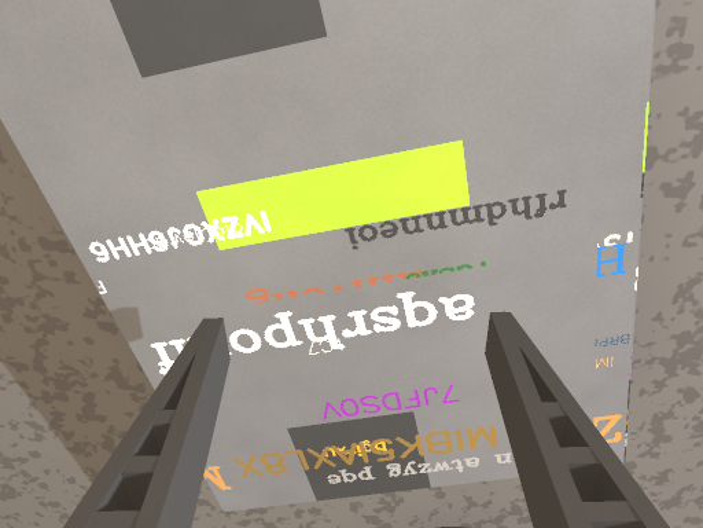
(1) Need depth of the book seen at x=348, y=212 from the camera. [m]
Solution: 0.161 metres
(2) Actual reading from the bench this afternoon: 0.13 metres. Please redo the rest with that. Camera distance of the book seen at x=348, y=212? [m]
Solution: 0.13 metres
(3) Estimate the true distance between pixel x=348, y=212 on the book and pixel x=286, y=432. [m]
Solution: 0.075 metres
